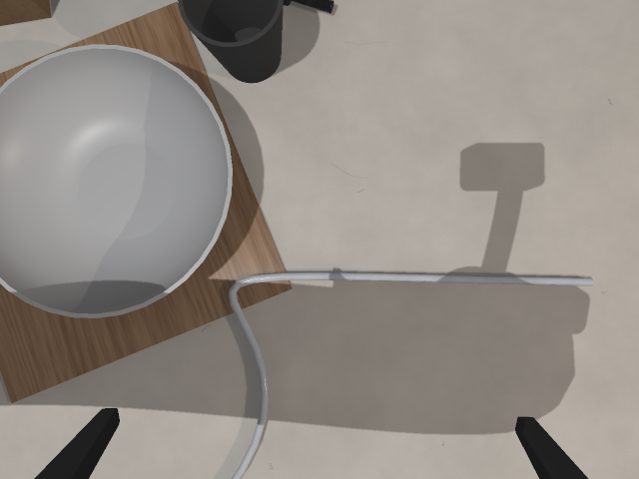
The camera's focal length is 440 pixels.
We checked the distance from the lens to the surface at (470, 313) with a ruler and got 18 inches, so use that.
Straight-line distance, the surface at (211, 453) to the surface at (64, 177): 13 inches.
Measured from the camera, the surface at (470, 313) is 18 inches away.
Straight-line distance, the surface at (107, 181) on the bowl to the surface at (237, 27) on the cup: 9 inches.
